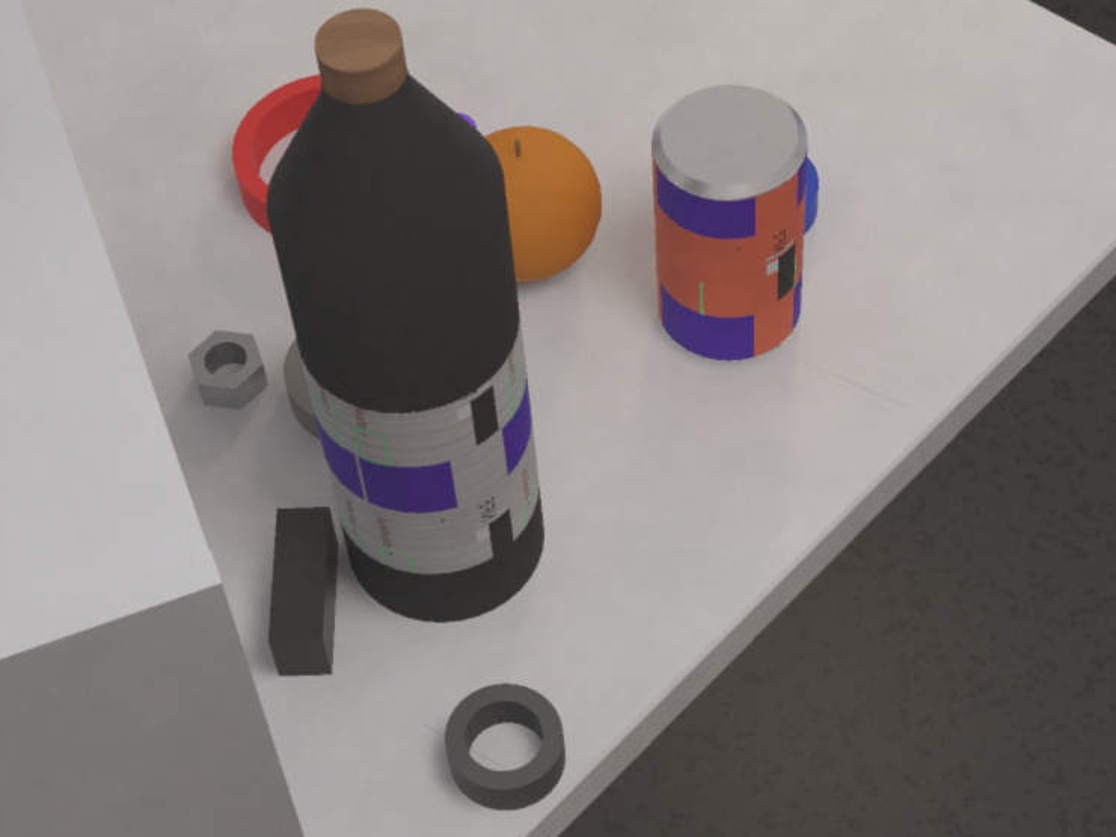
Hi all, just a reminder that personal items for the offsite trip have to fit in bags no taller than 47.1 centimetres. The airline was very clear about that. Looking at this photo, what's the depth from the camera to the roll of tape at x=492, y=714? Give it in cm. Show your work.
Actual size ≈ 4.8 cm
Opposite edges: (447, 758), (563, 735)
Size in the image = √((563 − 447)² + (758 − 735)²) = 118 px
Focal length ≈ 2340 px
Distance from the camera = focal length × actual size ÷ size in the image = 2340 × 4.8 ÷ 118 = 95.2 cm
